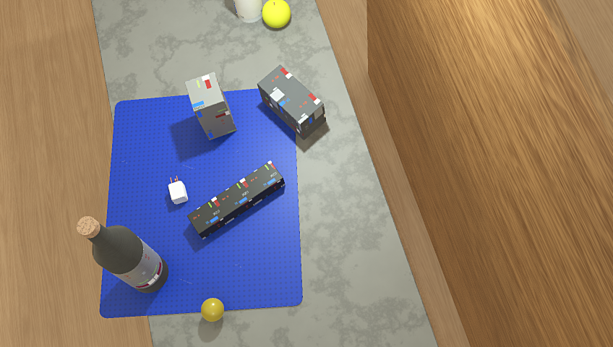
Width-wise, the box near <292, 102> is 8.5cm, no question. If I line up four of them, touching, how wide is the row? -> That comes to 34cm.
